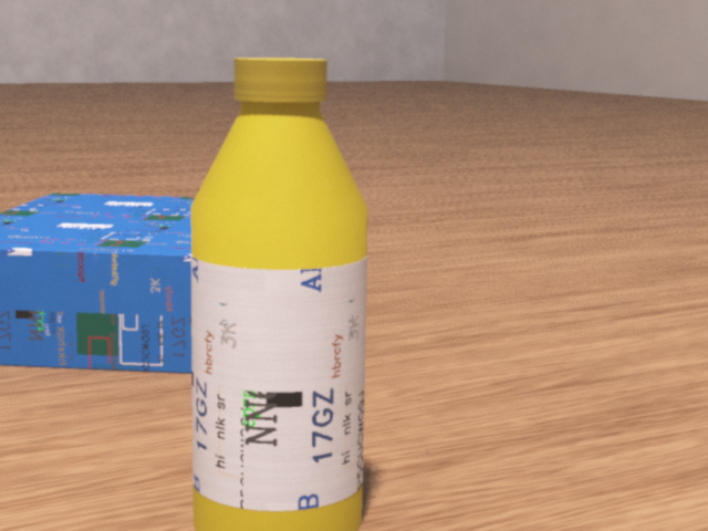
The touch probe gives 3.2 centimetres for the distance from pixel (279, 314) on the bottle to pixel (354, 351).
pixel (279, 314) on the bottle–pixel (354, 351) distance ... 3.2 centimetres
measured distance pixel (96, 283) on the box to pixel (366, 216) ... 23.8 centimetres
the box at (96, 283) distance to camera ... 59.8 centimetres
